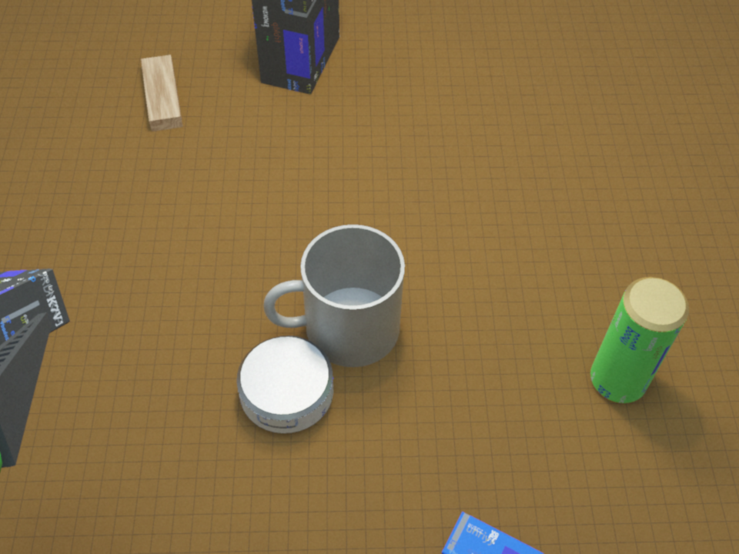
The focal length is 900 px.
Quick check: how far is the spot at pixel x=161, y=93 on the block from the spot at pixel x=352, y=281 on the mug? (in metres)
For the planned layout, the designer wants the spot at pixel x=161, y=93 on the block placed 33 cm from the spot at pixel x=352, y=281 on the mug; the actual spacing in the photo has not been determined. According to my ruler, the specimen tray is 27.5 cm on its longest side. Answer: 0.336
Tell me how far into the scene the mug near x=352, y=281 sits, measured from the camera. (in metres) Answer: 0.876
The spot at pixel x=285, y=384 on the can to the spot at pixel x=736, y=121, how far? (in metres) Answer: 0.617
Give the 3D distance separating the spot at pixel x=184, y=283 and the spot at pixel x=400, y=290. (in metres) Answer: 0.236
